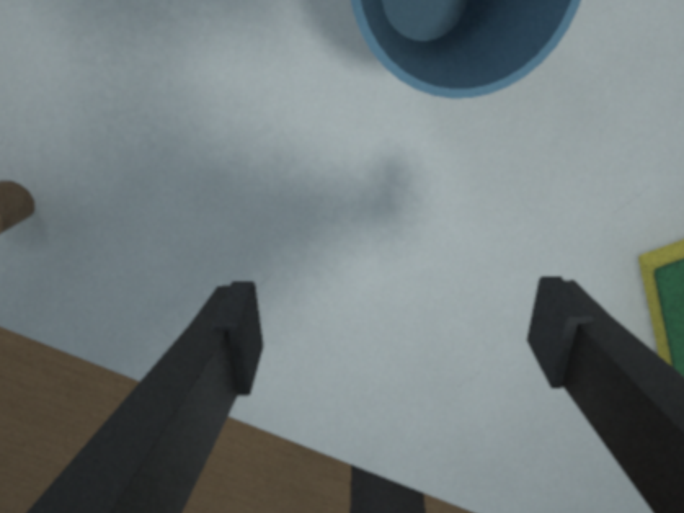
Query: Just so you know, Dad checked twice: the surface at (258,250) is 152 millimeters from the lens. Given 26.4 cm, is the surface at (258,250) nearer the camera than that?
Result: yep
